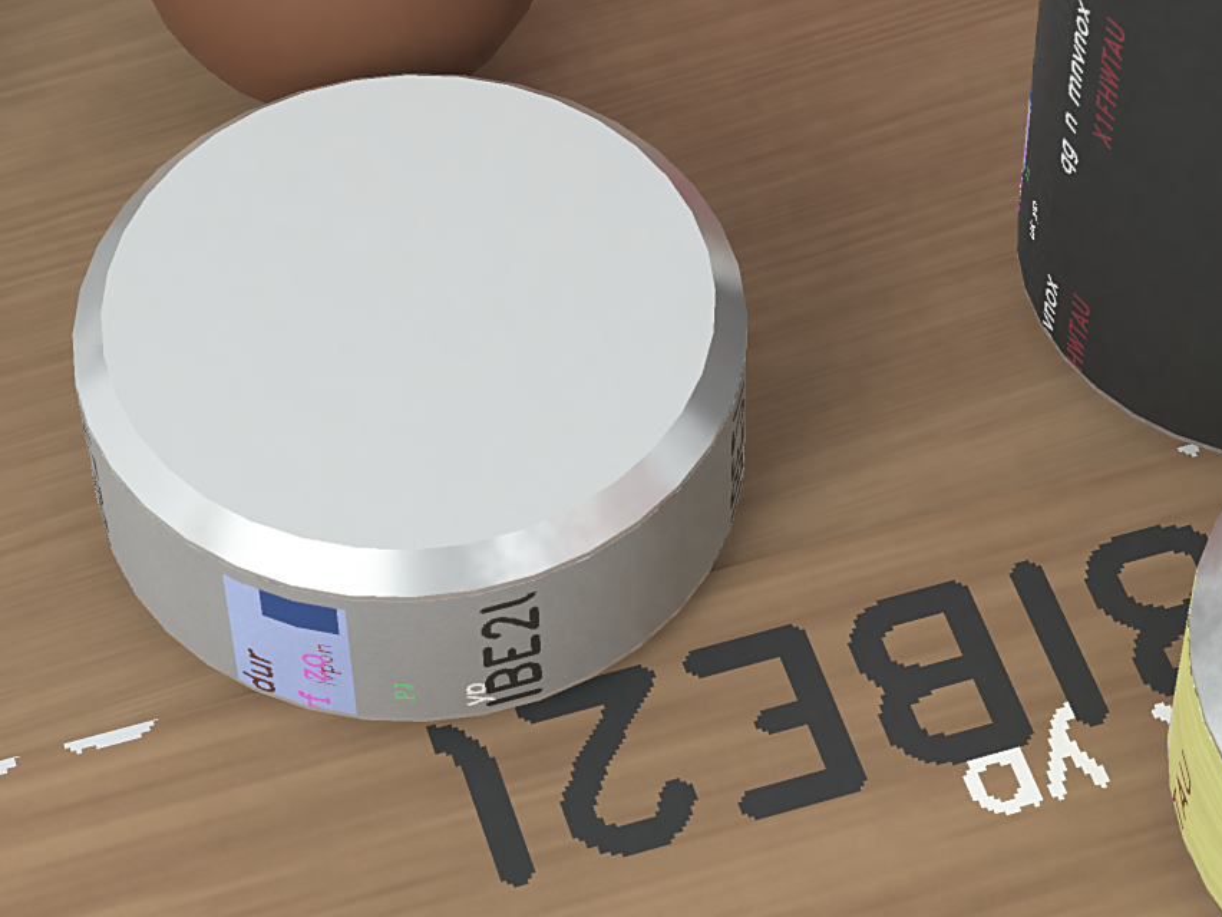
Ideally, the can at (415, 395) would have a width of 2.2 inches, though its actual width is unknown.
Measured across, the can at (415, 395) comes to 3.3 inches.
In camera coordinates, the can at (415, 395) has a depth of 19.6 inches.
